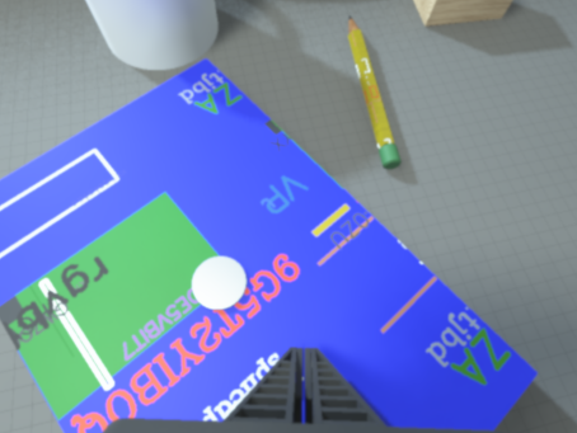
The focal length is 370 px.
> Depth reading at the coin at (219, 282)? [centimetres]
15.8 cm
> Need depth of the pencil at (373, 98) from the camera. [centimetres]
22.3 cm
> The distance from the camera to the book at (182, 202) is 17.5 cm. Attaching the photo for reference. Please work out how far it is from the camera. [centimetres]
17.5 cm
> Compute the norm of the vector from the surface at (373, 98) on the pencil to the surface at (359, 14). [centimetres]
8.6 cm
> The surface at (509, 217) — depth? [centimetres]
20.4 cm
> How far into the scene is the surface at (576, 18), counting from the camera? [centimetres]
27.1 cm
